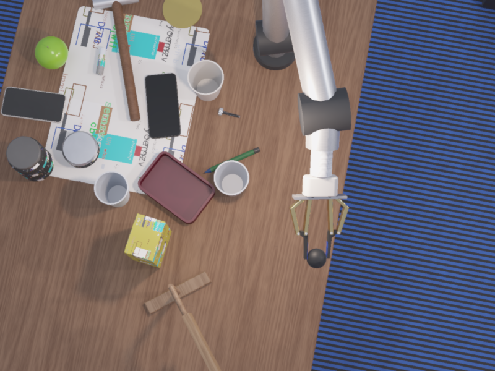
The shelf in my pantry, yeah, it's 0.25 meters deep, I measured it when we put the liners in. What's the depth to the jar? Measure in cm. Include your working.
Real size ≈ 7.9 cm
Opposite edges: (17, 171), (41, 145)
Size in the image = √((41 - 17)² + (171 - 145)²) = 35 px
Focal length ≈ 920 px
Distance = focal length · real size / size in the image = 920 · 7.9 / 35 = 207.7 cm
